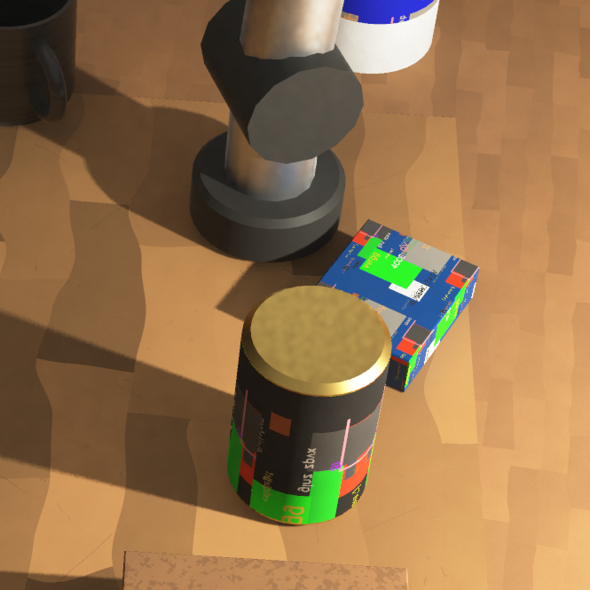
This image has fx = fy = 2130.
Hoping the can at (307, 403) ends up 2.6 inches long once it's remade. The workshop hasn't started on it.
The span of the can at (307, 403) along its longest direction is 5 inches.
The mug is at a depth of 50.4 inches.
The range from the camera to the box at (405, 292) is 46.7 inches.
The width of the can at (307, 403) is 2.8 inches.
